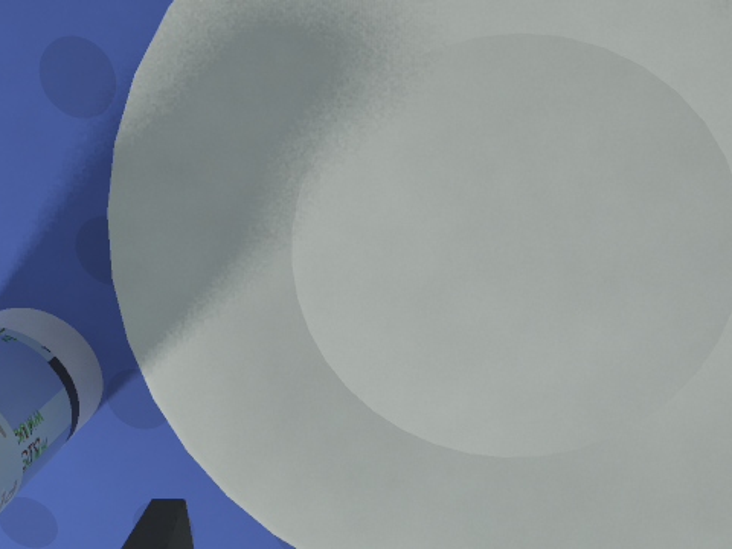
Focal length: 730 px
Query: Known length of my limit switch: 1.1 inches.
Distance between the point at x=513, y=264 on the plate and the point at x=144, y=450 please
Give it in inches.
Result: 5.5 inches
